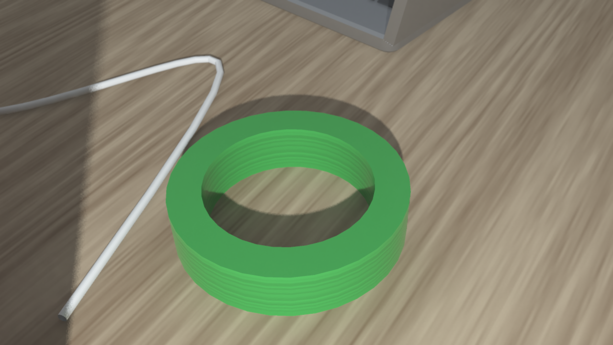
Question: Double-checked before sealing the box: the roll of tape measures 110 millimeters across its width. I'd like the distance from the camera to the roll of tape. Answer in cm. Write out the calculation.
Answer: Physical span ≈ 11.0 cm (from the question)
Opposite edges: (168, 213), (408, 213)
Span in the image = 408 - 168 = 240 px
Focal length ≈ 650 px
Distance from the camera = focal length * physical span / span in the image = 650 * 11.0 / 240 = 29.8 cm
